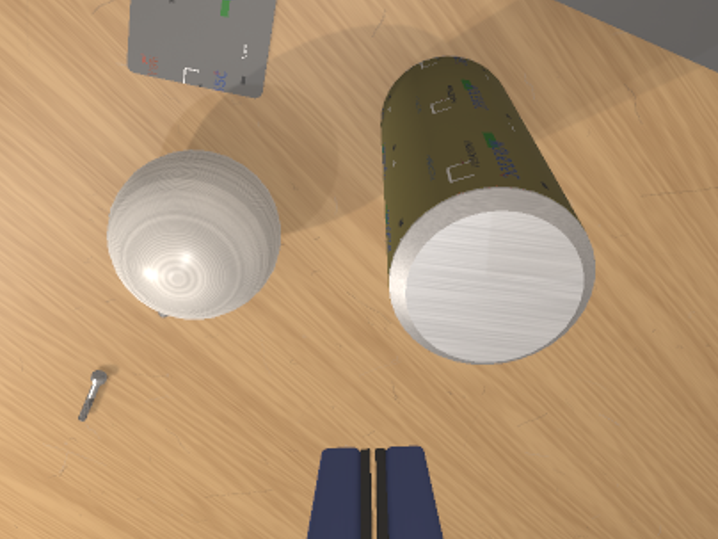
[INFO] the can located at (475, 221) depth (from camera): 6.8 inches
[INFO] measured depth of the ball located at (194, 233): 10.1 inches
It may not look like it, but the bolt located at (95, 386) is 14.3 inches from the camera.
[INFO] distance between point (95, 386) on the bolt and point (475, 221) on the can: 10.2 inches
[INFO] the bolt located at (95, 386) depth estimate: 14.3 inches
